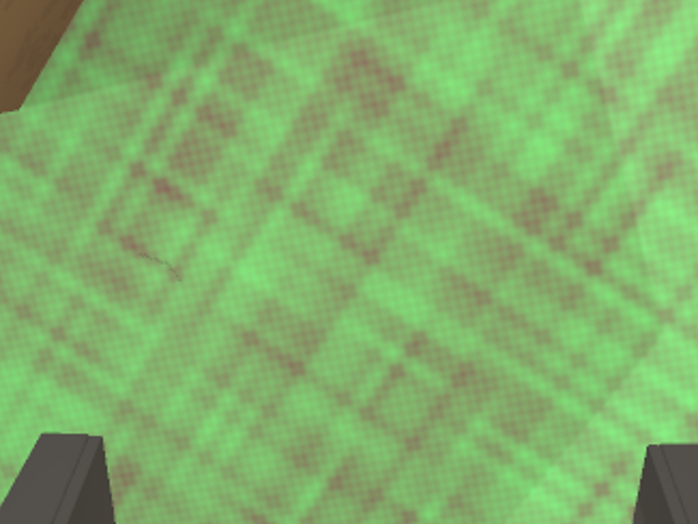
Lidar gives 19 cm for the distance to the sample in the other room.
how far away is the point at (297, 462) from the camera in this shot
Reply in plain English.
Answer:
Somewhere near 20 cm.
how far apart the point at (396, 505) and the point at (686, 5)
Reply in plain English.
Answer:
Close to 11.1 cm.
